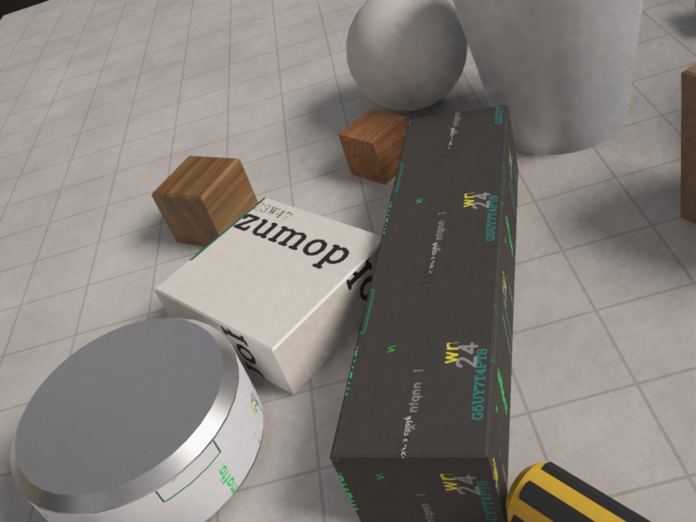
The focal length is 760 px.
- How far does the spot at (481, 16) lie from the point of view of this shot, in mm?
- 323 mm
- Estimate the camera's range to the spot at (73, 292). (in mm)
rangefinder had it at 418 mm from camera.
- 418 mm
